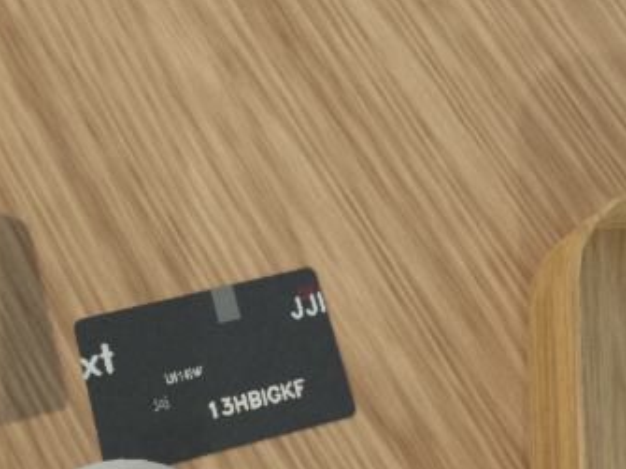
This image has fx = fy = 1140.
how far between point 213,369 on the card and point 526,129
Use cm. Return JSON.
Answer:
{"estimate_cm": 15.3}
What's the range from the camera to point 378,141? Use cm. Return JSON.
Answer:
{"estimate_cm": 42.5}
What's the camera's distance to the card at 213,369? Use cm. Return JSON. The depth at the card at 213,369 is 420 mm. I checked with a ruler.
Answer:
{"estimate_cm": 42}
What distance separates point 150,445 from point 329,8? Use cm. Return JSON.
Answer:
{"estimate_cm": 19.6}
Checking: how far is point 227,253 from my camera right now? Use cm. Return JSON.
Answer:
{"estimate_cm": 43.6}
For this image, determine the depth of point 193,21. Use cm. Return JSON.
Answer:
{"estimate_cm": 46.5}
